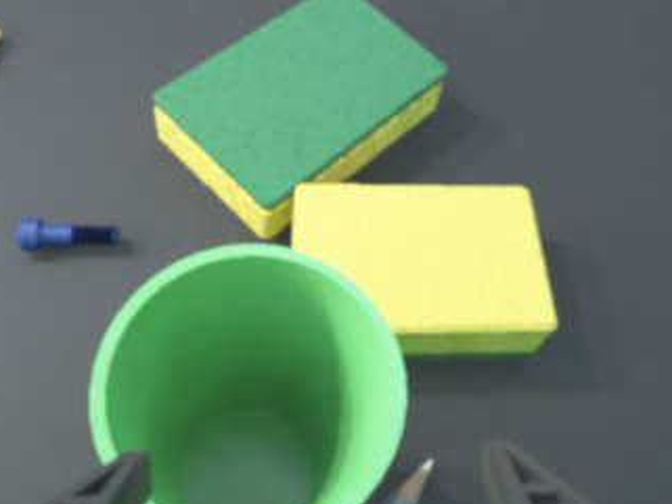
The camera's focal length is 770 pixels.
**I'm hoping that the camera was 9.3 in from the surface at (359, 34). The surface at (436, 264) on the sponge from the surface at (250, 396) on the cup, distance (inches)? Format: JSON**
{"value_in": 3.1}

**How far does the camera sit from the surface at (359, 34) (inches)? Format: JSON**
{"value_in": 12.9}

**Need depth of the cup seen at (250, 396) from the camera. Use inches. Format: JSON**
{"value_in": 10.4}

